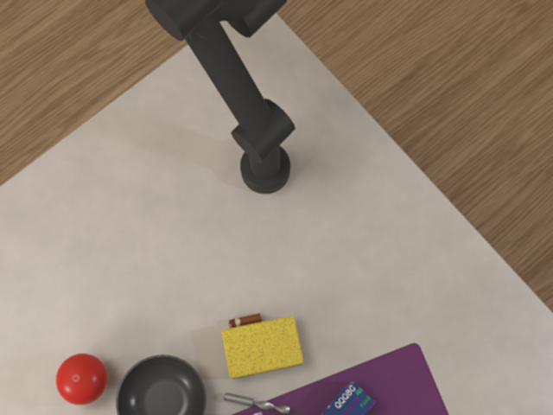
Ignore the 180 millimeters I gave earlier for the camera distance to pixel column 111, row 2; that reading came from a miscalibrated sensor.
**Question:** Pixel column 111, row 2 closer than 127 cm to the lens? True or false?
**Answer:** false

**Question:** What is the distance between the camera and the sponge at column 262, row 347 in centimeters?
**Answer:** Somewhere near 117 cm.

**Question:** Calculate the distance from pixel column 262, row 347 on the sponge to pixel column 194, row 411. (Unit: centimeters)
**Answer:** roughly 13.8 cm

